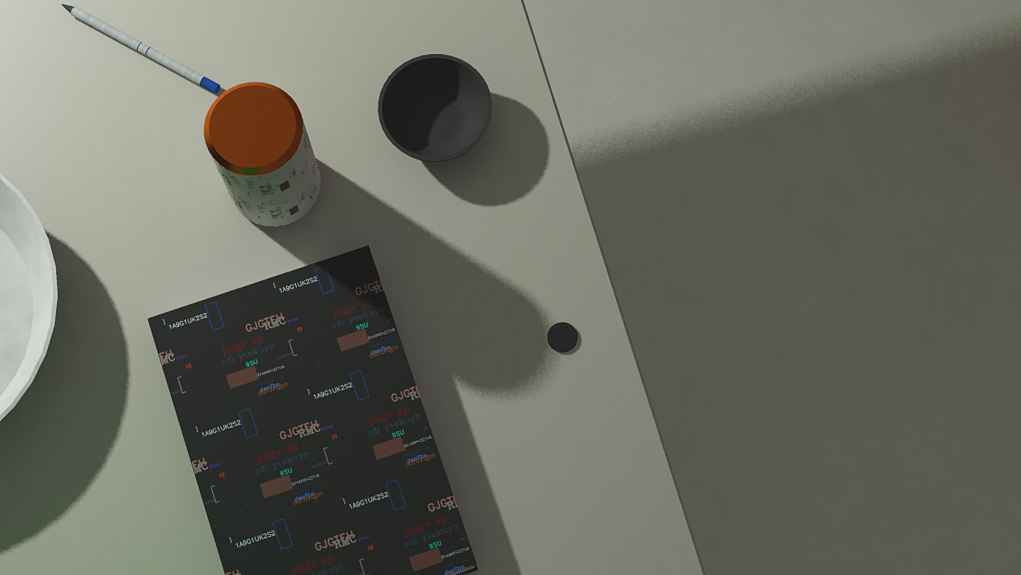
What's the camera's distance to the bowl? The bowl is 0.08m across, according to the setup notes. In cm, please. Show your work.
True size ~ 8.0 cm (your figure)
Edges: (378, 107), (491, 107)
Size in pixels = 491 - 378 = 113 px
Focal length ~ 1860 px
Distance from the camera = focal length * true size / size in pixels = 1860 * 8.0 / 113 = 131.7 cm
